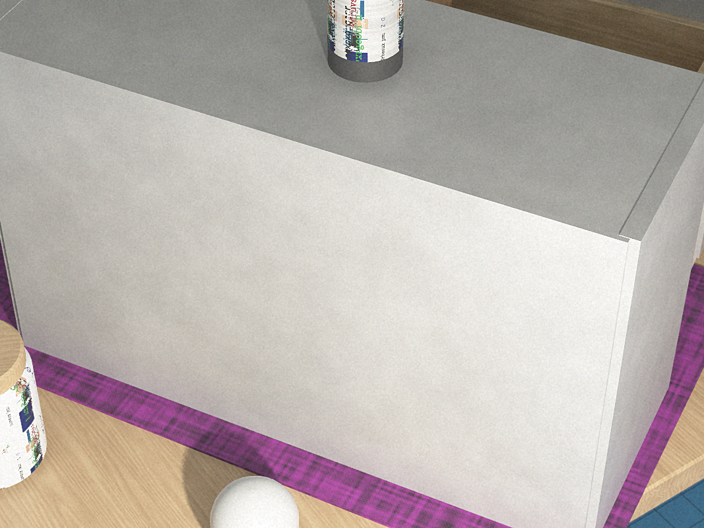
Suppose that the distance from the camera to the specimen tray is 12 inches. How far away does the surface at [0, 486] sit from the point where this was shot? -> approximately 43.1 inches
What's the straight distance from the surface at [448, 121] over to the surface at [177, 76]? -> approximately 6.6 inches
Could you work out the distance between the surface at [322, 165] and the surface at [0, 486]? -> approximately 13.1 inches
